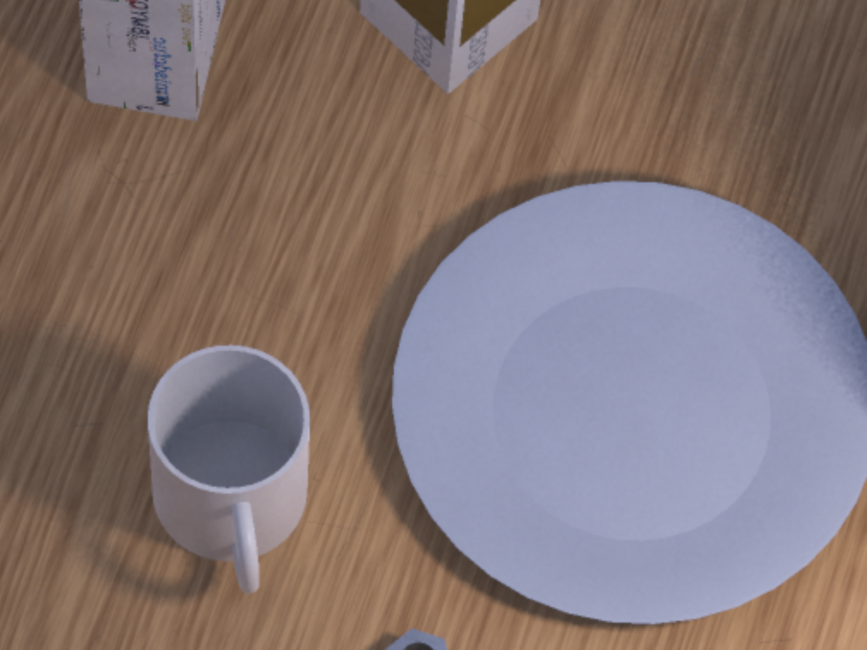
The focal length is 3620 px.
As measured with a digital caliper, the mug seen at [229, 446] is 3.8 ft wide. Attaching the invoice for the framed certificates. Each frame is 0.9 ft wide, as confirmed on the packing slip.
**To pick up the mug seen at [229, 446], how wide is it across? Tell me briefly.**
About 0.3 ft, going by the photo. Is 3.8 ft a typo?

